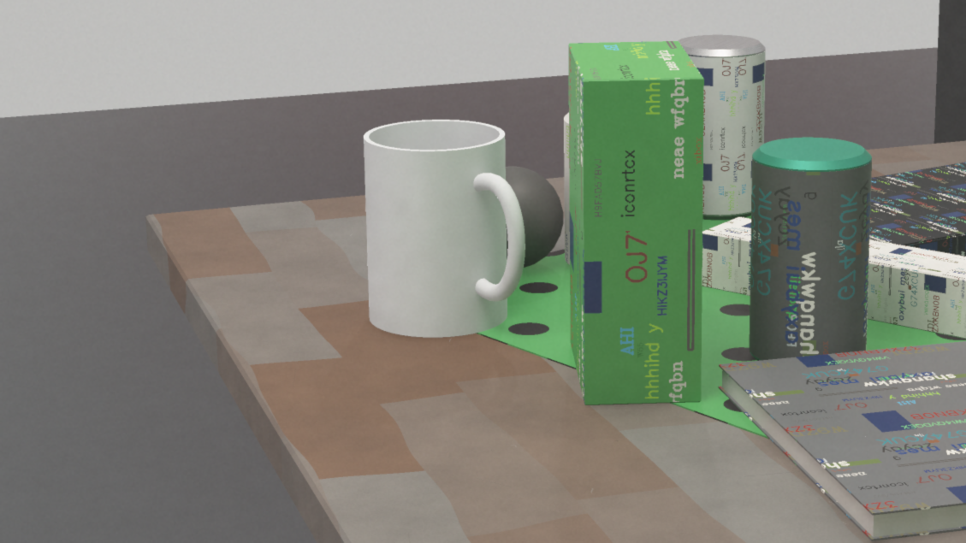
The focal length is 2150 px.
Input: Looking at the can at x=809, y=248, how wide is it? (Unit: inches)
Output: 2.6 inches.
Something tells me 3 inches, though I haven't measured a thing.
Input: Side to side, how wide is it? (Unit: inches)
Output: 2.6 inches.
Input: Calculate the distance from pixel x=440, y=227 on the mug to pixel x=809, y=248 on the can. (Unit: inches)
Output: 8.6 inches.
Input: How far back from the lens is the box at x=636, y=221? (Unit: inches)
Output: 44.4 inches.
